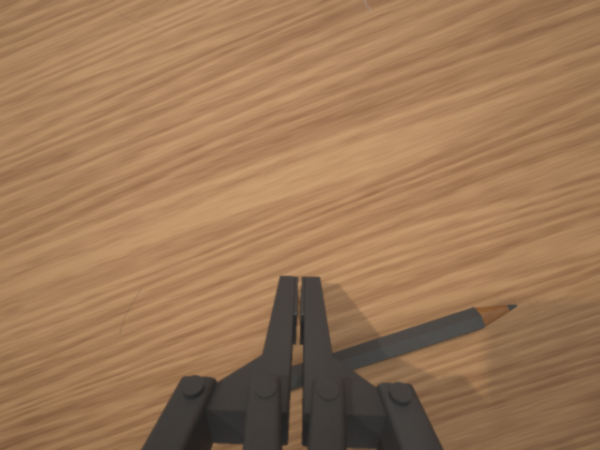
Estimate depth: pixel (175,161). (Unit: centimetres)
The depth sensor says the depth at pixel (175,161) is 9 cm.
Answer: 9 centimeters
